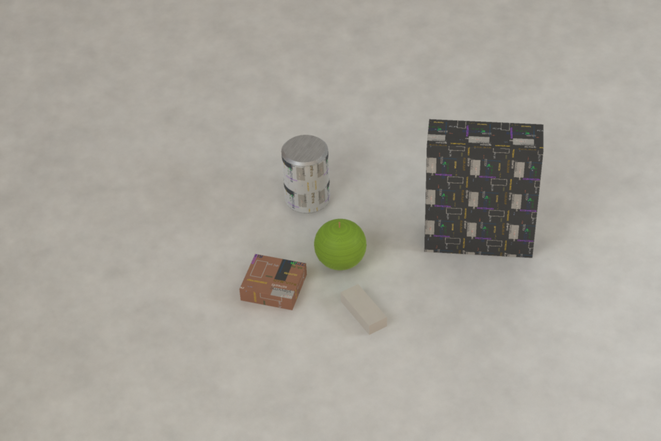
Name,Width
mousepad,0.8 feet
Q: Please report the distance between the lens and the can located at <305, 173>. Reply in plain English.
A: That's 6.9 feet.
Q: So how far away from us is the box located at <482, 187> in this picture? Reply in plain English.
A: Its depth is about 6.6 feet.
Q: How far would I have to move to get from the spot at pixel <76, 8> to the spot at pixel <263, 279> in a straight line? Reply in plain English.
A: 2.8 feet
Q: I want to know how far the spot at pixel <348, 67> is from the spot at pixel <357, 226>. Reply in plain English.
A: That's roughly 1.6 feet.
